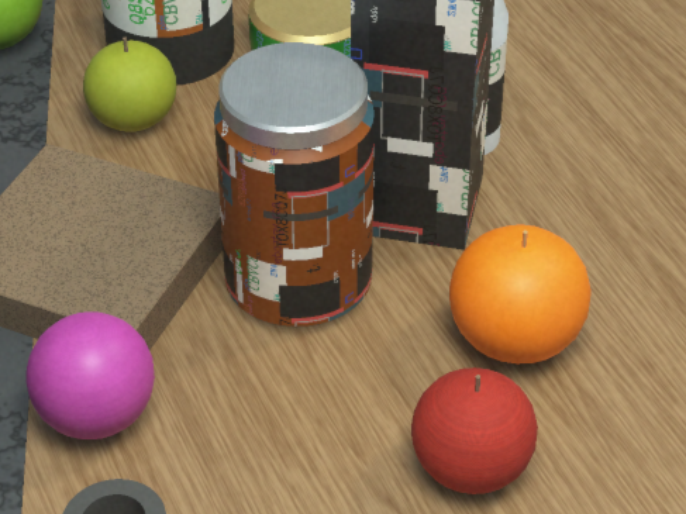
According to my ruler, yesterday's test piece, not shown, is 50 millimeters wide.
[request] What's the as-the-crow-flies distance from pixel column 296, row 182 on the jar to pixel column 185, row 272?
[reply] Approx. 115 millimeters
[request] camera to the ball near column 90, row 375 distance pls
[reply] Approx. 854 millimeters
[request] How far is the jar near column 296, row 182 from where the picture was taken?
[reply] Approx. 880 millimeters
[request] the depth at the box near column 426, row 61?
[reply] Approx. 919 millimeters
